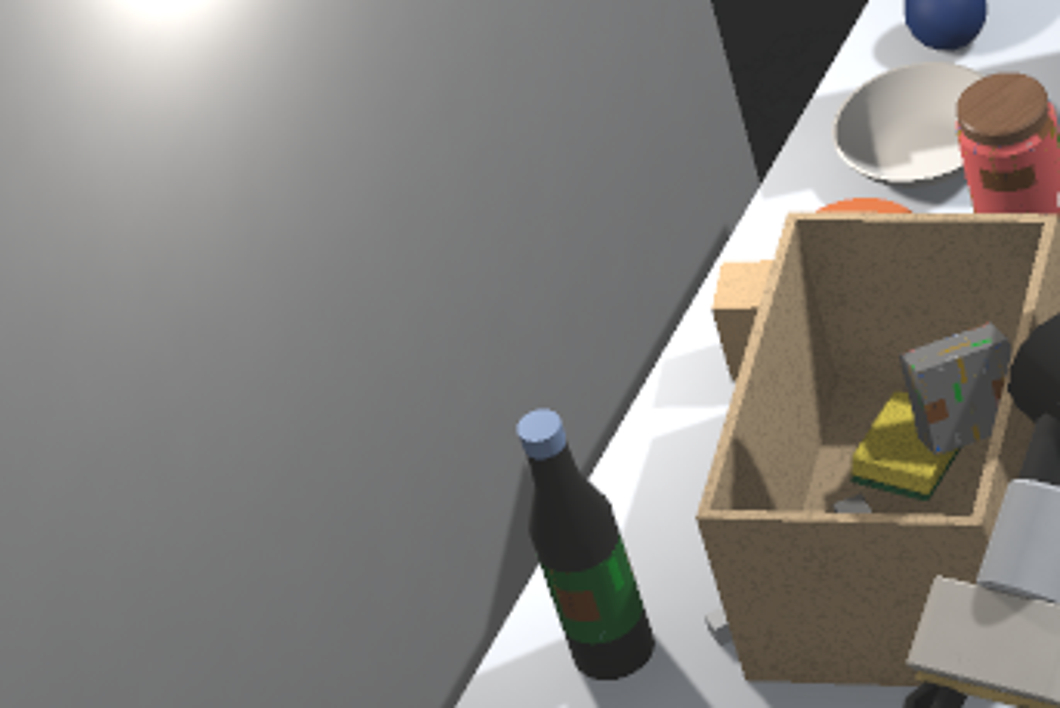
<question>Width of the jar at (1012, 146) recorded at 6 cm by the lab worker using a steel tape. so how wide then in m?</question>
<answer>0.06</answer>
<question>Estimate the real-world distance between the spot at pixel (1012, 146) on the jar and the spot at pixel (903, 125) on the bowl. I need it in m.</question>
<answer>0.19</answer>
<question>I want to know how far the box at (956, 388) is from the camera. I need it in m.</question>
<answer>2.62</answer>
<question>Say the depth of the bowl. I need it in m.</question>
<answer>2.89</answer>
